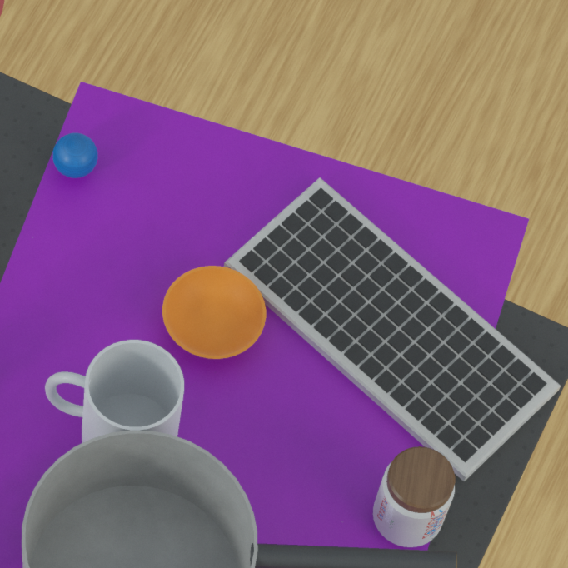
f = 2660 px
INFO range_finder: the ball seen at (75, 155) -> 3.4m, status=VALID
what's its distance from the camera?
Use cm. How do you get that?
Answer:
Distance from the camera ≈ 340.0 cm (your figure)
No estimate is needed, so the answer is 340.0 cm.
